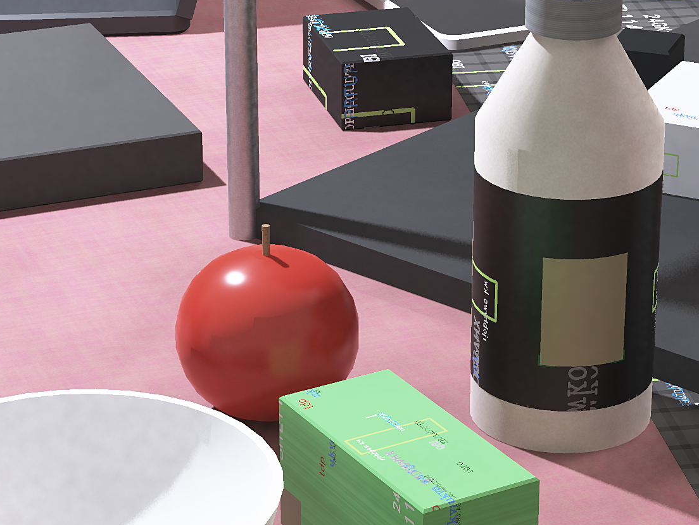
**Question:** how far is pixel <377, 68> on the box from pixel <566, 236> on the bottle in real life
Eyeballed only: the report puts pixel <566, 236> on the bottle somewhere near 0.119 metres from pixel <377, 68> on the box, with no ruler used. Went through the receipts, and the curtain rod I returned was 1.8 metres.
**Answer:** 0.309 metres

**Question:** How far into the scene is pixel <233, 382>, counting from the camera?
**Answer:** 0.815 metres

